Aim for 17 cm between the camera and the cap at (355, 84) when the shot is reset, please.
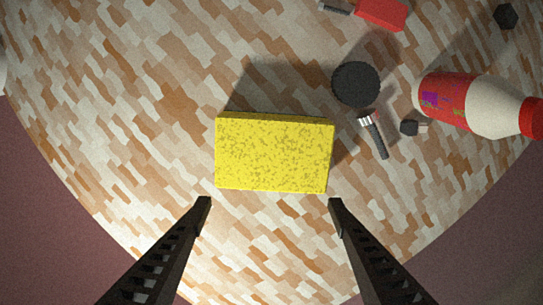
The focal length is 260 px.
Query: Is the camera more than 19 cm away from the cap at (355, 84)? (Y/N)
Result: Y
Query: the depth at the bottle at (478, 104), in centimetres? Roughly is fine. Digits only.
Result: 16
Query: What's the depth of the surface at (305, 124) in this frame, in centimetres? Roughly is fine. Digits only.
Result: 24
